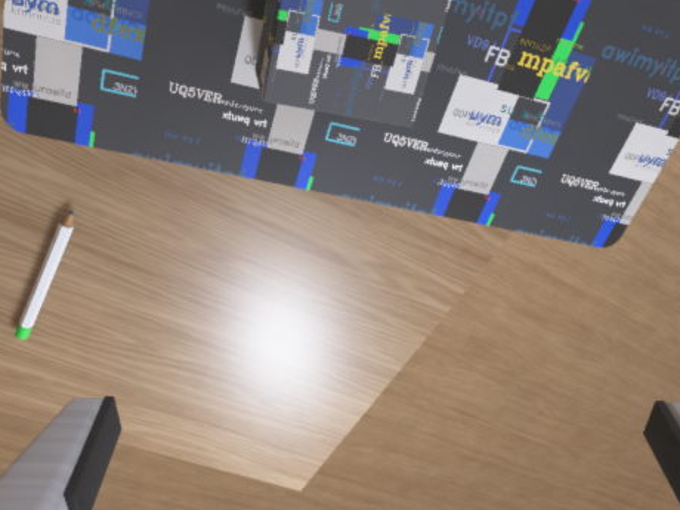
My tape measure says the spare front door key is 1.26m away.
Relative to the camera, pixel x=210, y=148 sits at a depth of 0.44m.
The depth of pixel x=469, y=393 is 1.64m.
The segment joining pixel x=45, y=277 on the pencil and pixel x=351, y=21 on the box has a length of 0.28m.
